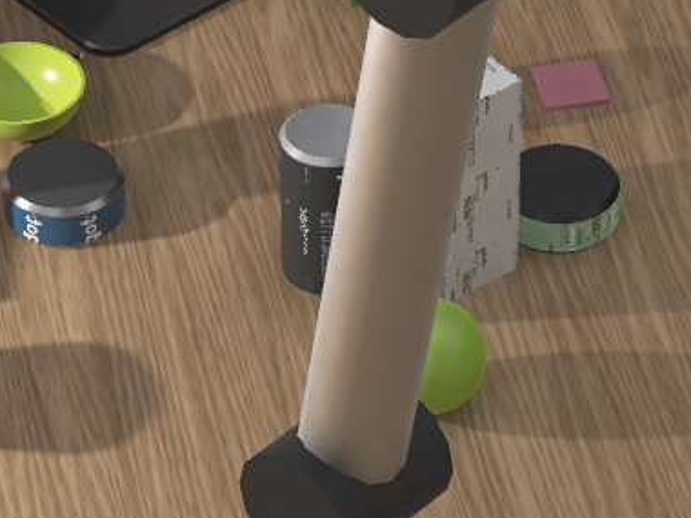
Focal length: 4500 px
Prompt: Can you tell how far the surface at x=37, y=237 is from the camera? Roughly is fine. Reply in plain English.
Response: 10 feet or so.

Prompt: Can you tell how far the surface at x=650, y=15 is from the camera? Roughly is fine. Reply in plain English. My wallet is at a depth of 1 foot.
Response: Roughly 11 feet from the viewpoint.

